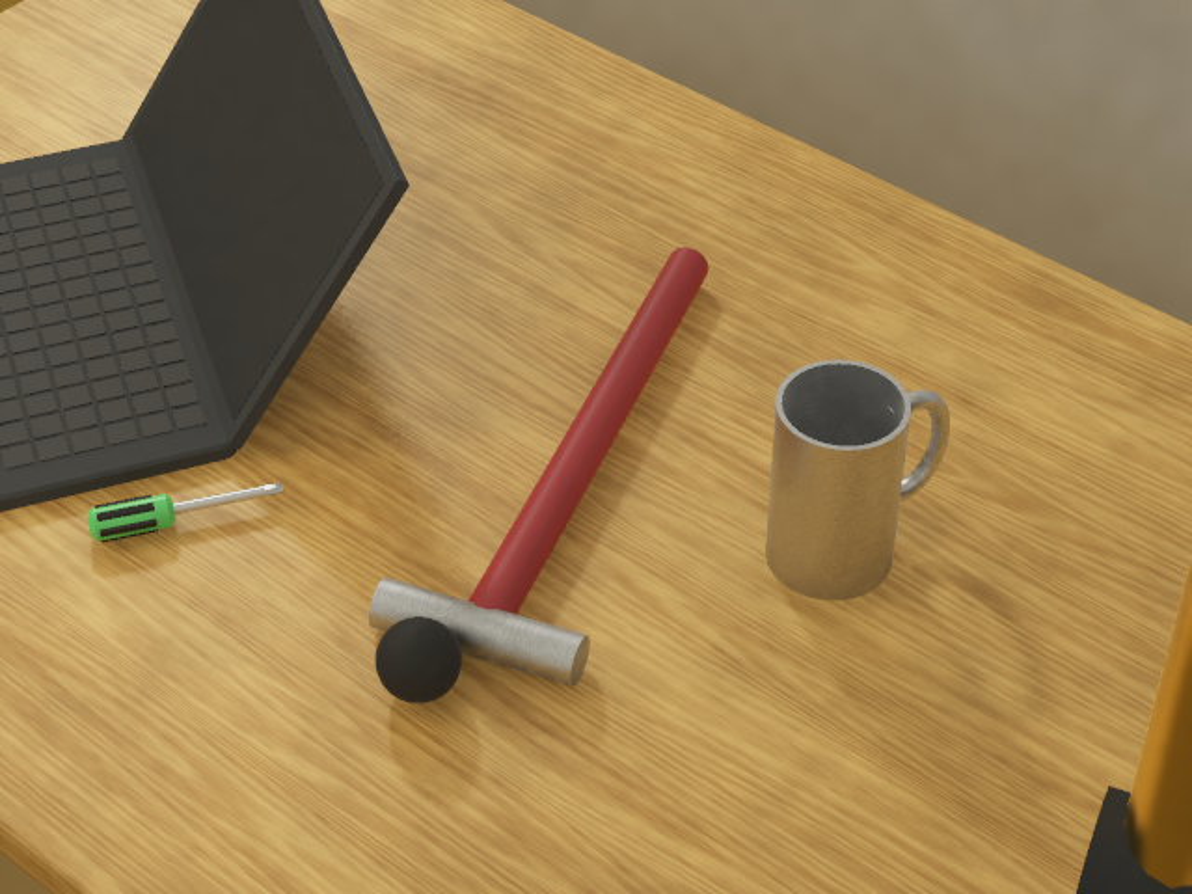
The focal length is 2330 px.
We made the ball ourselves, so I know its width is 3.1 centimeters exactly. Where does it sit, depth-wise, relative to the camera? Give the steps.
True size = 3.1 cm (given)
Endpoints: (388, 690), (449, 629)
Apparent size = sqrt((449 - 388)^2 + (690 - 629)^2) = 86 px
Depth = focal length * true size / apparent size = 2330 * 3.1 / 86 = 84.0 cm
